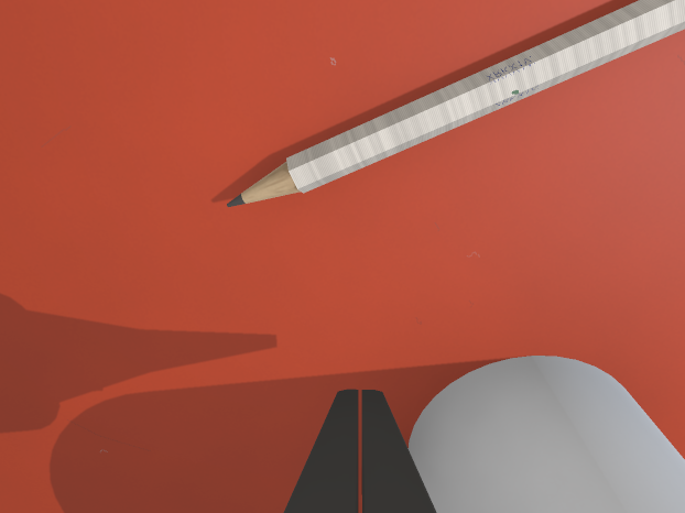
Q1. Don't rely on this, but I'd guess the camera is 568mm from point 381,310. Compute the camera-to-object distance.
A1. 128mm

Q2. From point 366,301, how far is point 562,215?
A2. 55mm

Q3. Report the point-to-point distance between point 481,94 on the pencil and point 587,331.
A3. 76mm

